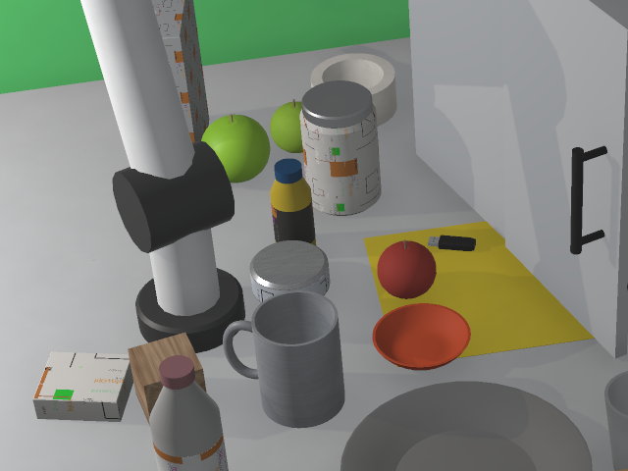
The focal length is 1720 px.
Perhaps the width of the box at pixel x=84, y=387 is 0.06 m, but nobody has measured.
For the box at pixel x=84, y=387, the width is 0.09 m.
